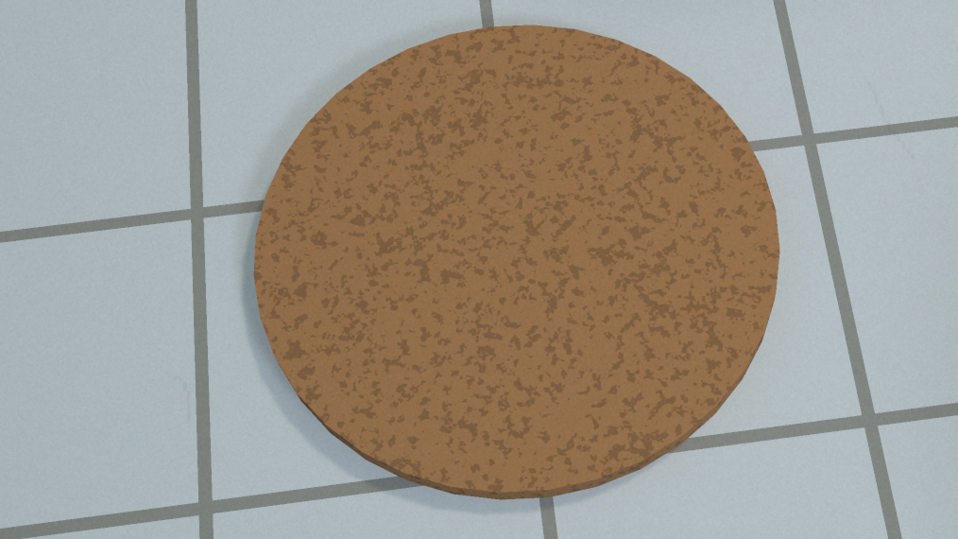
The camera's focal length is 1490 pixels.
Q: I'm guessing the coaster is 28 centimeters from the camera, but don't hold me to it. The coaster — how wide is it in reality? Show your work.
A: Depth ≈ 27.1 cm
Endpoints: (254, 276), (778, 248)
Span in the image = √((778 - 254)² + (276 - 248)²) = 525 px
Physical span = depth · span in the image / focal length = 27.1 · 525 / 1490 = 9.5 cm
